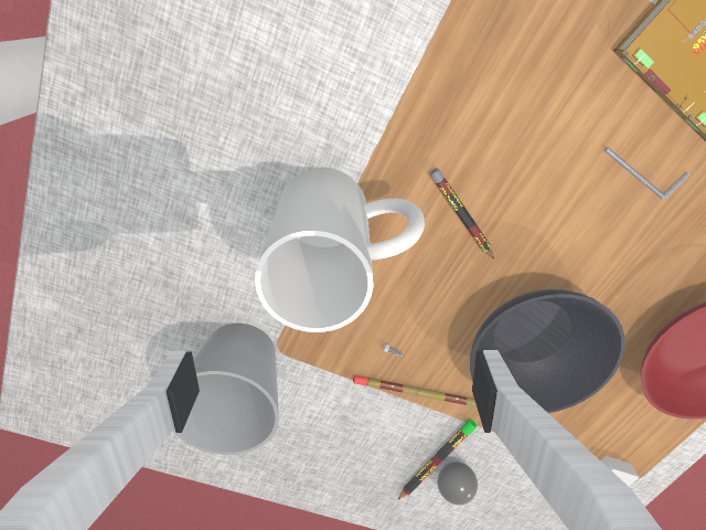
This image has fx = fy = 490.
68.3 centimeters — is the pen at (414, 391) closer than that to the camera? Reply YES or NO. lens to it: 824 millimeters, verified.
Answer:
NO
